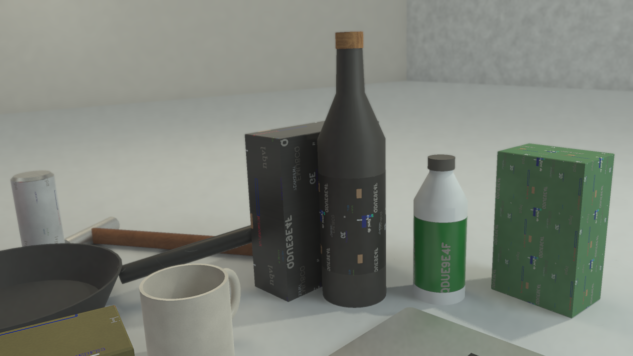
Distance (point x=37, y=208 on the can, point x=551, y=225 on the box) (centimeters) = 63.4
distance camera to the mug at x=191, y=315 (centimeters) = 44.9
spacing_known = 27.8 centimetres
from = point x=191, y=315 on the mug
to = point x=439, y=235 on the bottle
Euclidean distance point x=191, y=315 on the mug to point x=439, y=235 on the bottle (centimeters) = 27.8
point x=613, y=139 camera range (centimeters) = 153.2
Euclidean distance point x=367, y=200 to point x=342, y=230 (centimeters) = 4.3
